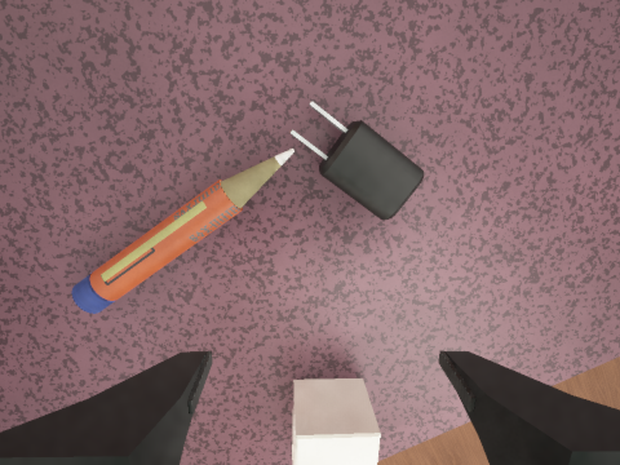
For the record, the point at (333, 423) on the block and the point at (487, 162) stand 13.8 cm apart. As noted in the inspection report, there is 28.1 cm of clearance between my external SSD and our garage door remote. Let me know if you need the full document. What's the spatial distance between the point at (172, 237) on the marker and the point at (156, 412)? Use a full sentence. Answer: The vector from the point at (172, 237) on the marker to the point at (156, 412) has a length of 8.1 cm.
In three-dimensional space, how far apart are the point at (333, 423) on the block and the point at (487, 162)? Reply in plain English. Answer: Straight-line distance, the point at (333, 423) on the block to the point at (487, 162): 13.8 cm.
